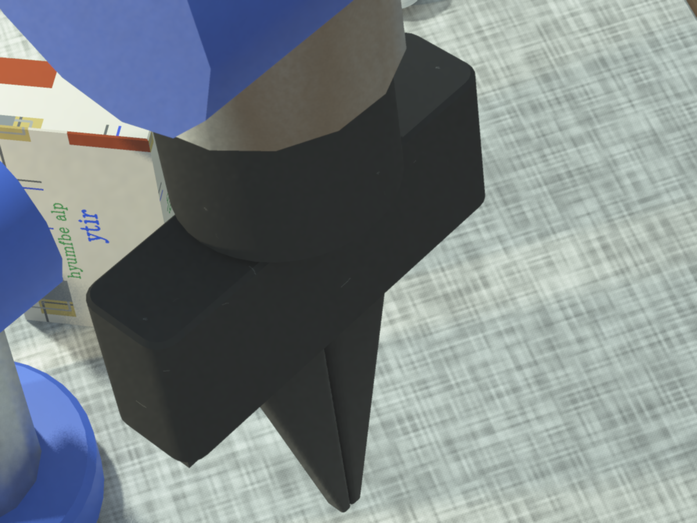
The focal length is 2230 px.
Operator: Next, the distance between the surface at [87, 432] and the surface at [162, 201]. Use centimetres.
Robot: Close to 12.3 cm.
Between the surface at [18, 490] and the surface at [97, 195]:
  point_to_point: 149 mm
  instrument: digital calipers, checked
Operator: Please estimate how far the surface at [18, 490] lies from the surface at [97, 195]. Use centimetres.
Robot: The answer is 14.9 cm.
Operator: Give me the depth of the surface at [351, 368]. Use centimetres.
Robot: 70.2 cm.
